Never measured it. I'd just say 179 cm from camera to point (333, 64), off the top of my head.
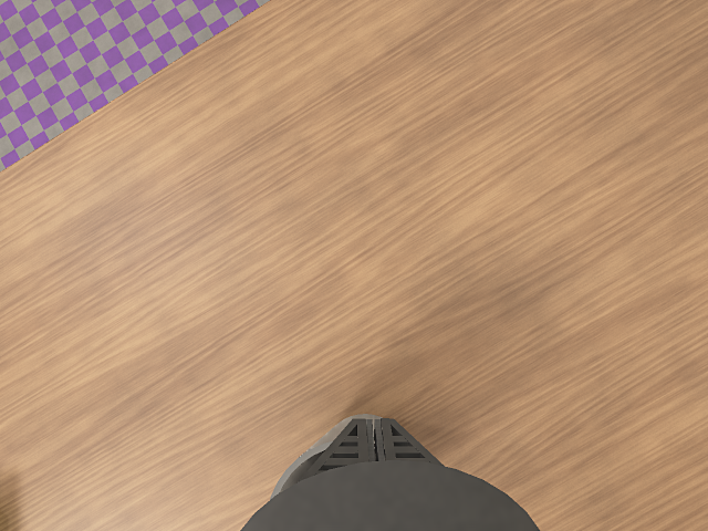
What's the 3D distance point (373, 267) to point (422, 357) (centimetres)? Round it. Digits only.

7

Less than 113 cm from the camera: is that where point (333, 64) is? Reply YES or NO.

YES

